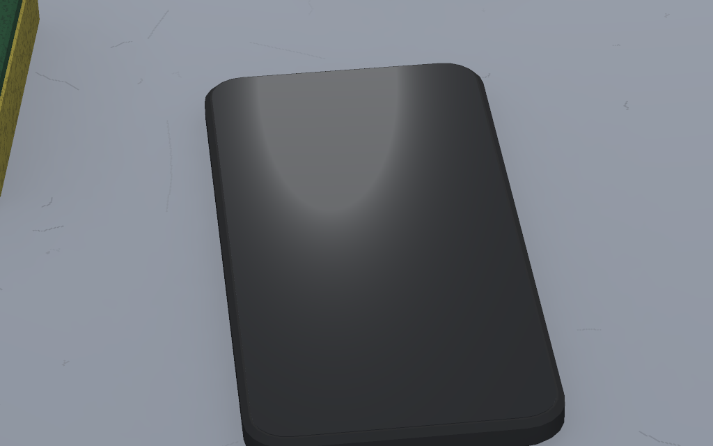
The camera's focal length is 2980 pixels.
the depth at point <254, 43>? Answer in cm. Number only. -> 81.3
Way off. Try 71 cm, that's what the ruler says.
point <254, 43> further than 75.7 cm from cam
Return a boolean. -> false
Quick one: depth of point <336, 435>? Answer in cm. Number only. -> 58.1
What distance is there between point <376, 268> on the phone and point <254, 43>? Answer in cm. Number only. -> 10.4
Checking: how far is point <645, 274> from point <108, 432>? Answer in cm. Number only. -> 12.2
